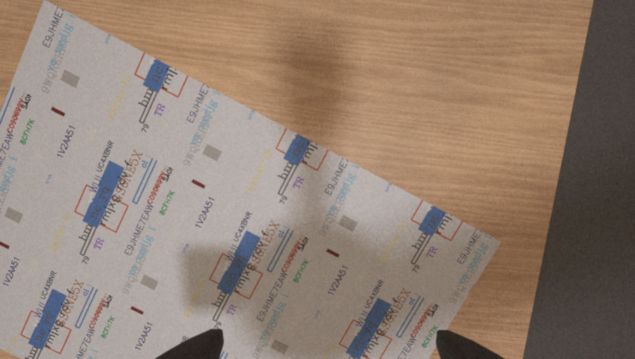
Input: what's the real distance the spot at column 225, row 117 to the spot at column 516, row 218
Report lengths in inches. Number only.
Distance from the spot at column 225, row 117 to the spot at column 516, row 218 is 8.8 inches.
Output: 8.8
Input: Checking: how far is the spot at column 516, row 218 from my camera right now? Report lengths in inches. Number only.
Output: 8.7
